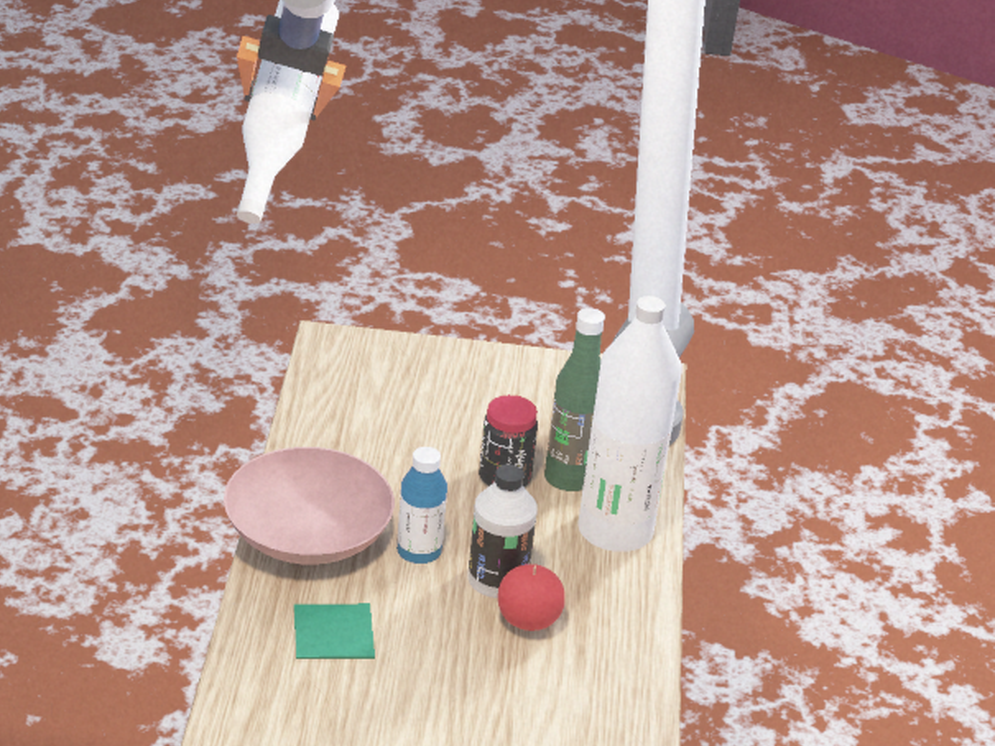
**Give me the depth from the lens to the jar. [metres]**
approx. 2.37 meters

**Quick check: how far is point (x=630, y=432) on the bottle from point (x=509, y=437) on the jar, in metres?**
approx. 0.18 meters

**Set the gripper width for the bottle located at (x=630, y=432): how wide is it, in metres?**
approx. 0.08 meters

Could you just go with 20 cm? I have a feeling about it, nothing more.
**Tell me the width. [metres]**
approx. 0.08 meters

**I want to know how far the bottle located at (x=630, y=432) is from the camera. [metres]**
approx. 2.25 meters

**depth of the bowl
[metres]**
approx. 2.38 meters

